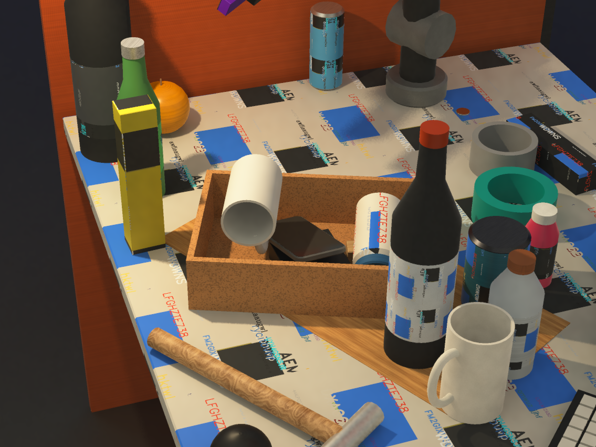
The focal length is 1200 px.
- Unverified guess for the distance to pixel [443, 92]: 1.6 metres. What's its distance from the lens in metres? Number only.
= 1.89
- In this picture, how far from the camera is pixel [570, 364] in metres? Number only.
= 1.4
